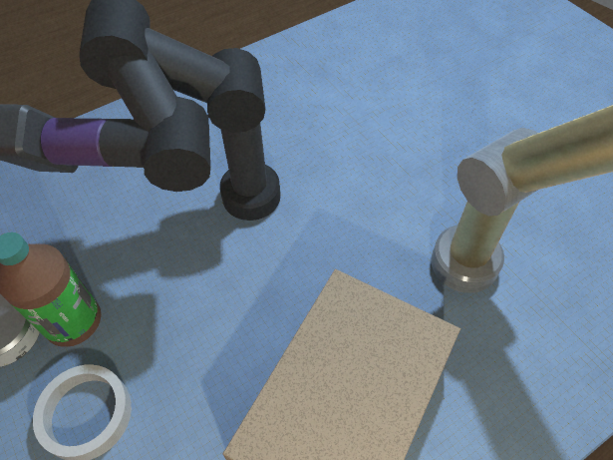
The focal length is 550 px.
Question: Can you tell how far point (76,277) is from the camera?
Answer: 0.6m

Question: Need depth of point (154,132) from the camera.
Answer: 0.5m

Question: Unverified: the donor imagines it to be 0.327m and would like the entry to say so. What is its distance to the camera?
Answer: 0.5m

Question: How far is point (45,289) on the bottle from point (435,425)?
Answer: 0.43m

